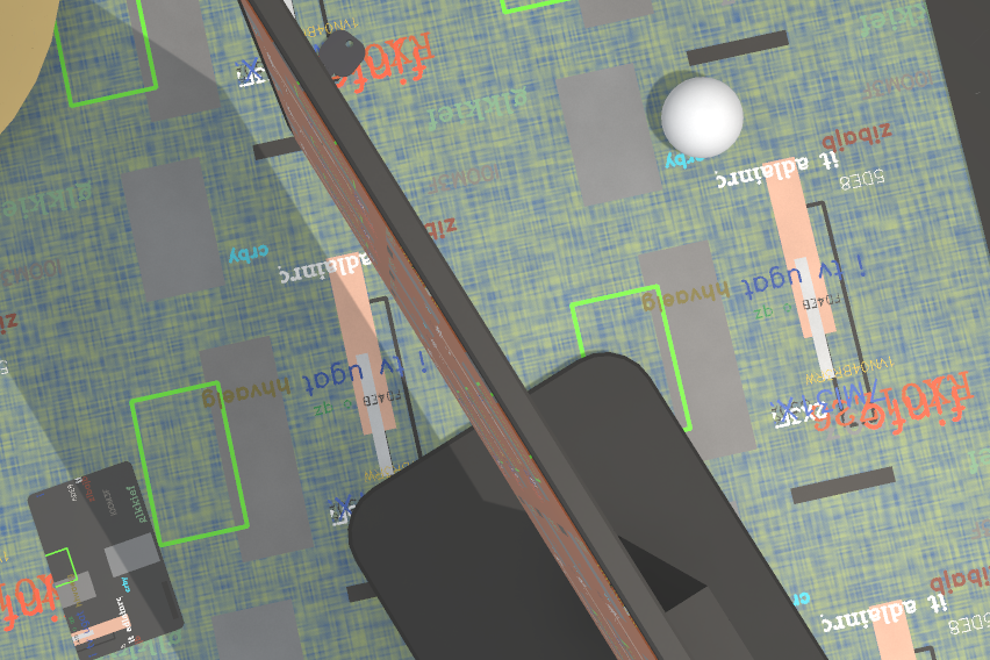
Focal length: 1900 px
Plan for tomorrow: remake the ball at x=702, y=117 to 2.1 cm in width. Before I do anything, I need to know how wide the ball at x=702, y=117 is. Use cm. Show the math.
Distance ≈ 92.3 cm
Opposite edges: (673, 146), (730, 89)
Size in pixels = √((730 - 673)² + (146 - 89)²) = 81 px
True size = distance · size in pixels / focal length = 92.3 · 81 / 1900 = 3.9 cm
